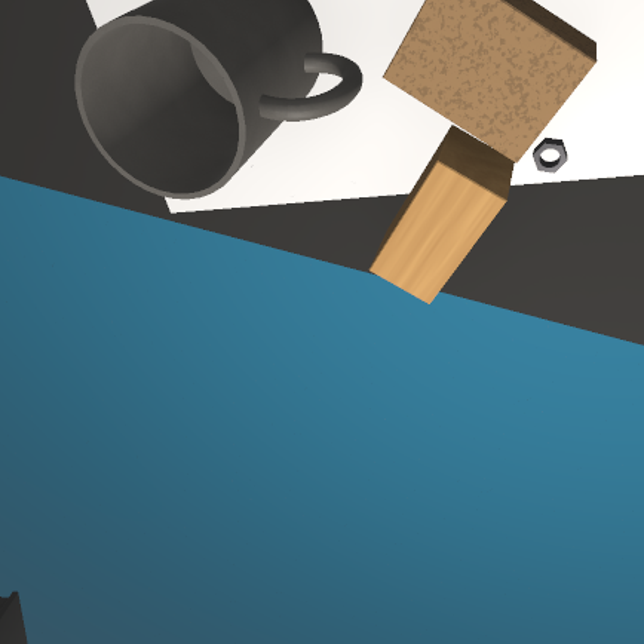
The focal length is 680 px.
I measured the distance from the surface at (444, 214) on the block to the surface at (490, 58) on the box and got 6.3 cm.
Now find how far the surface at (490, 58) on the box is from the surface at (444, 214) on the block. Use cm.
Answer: 6.3 cm
